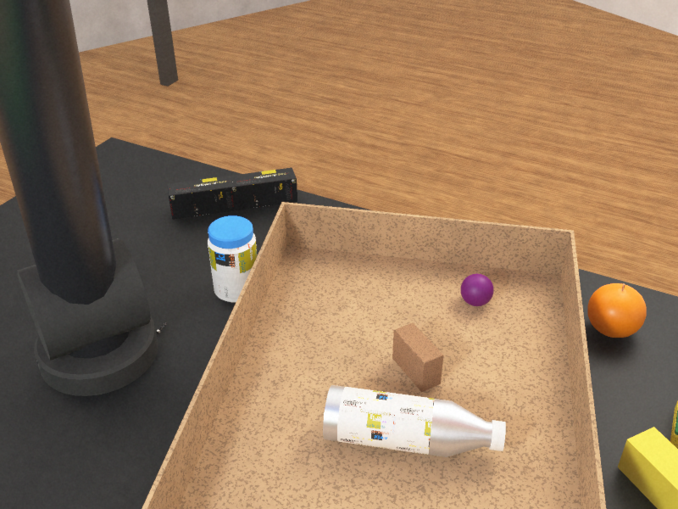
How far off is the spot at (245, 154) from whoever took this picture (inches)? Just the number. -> 117.4
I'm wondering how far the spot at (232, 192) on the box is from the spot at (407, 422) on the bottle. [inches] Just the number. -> 20.9
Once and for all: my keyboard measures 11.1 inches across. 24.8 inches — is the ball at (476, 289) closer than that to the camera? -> No.
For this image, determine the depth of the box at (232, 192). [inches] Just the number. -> 45.2
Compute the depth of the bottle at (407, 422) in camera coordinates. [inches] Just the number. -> 29.7
